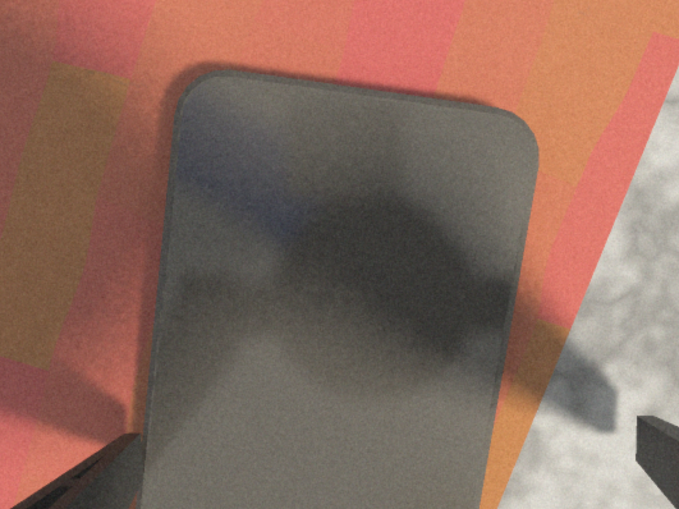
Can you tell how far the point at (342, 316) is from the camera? 136 mm
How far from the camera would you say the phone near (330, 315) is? 136 mm
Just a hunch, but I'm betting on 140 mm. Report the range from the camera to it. 136 mm
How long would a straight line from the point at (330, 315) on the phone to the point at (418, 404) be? 27 mm
